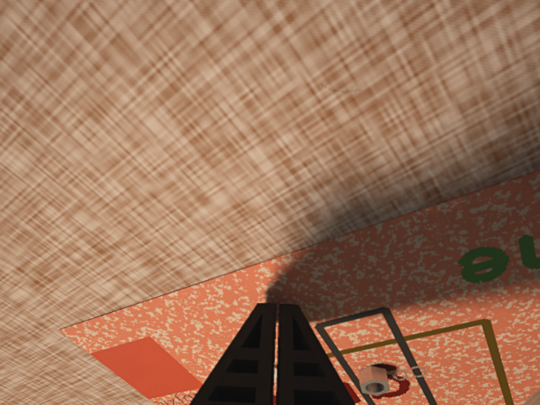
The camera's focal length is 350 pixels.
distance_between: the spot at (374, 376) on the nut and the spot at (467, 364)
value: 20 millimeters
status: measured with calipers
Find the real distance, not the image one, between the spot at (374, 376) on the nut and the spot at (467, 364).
20 millimeters.
